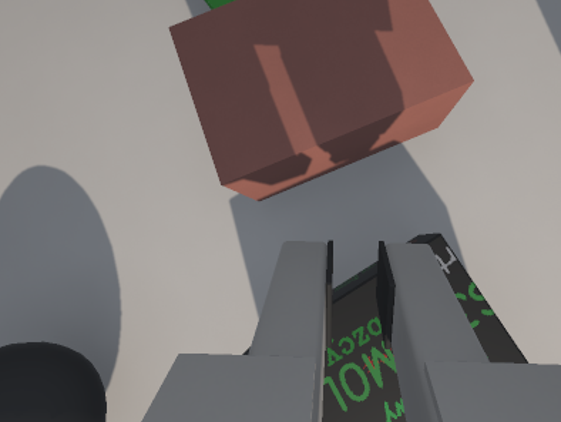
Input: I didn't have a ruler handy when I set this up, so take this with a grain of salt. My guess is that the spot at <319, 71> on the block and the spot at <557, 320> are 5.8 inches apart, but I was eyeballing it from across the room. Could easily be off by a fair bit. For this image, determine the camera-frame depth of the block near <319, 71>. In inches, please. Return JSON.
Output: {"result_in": 4.3}
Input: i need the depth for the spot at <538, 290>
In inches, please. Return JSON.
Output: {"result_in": 5.2}
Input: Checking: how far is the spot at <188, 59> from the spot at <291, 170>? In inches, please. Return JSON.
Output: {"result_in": 2.2}
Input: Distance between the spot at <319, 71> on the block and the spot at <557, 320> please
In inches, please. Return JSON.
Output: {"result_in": 5.4}
